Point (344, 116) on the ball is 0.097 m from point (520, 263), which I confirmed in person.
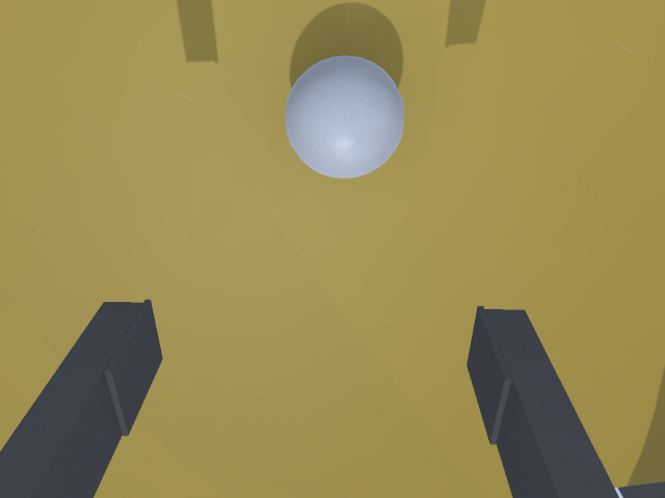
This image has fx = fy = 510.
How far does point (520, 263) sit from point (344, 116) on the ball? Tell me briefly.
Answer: From what you told me, 0.097 m.
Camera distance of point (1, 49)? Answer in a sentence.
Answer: The depth is 0.128 m.
